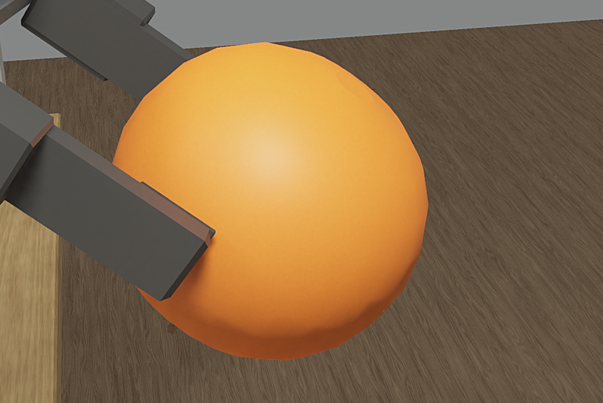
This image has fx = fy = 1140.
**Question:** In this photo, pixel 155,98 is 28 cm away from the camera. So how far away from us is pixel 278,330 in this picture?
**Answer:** 27.1 cm.

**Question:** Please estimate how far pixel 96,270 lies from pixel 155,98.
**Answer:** 261.7 cm.

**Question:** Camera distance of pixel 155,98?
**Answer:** 28 cm.

